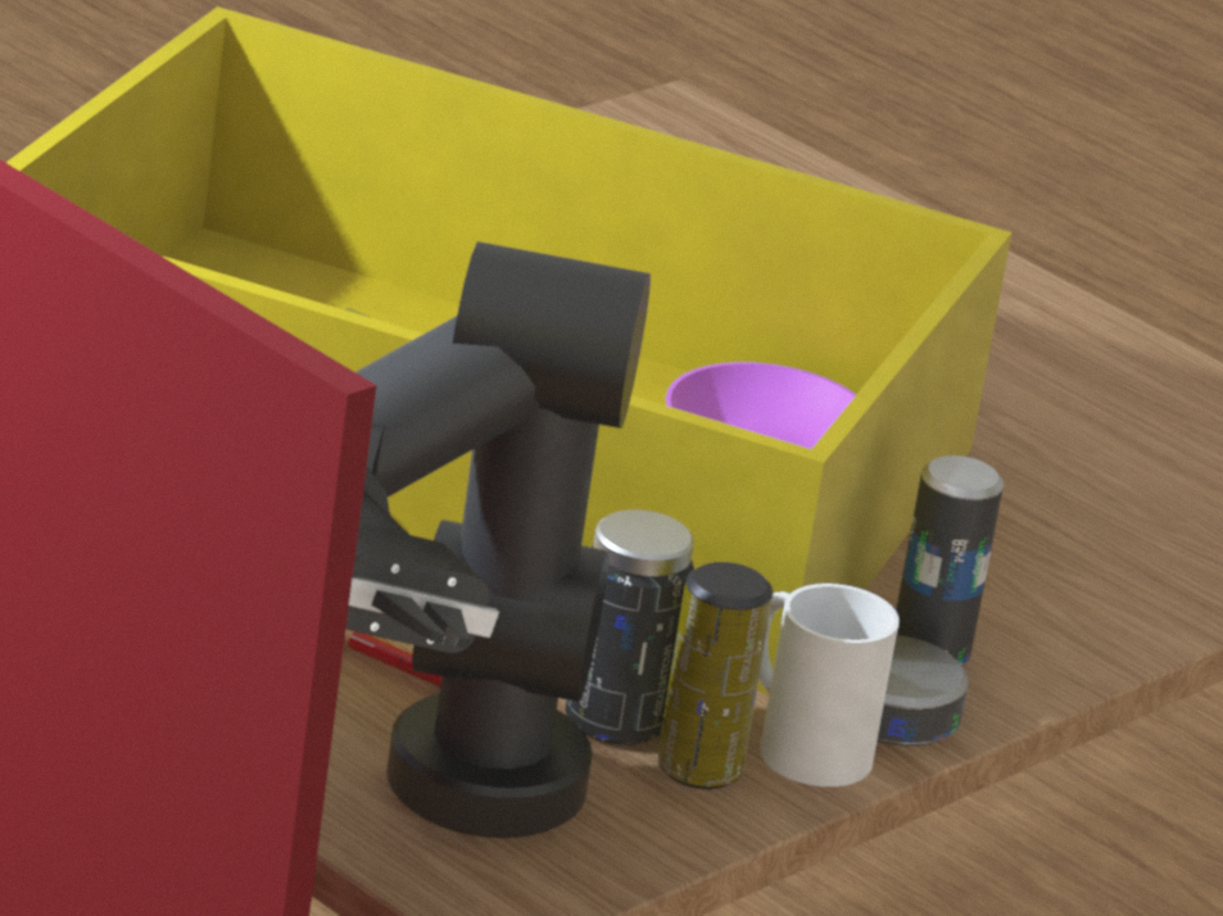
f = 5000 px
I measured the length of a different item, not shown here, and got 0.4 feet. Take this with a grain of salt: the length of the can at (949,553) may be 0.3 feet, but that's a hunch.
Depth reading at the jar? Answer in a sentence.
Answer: That's 9.9 feet.
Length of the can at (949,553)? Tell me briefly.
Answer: 0.4 feet, roughly.
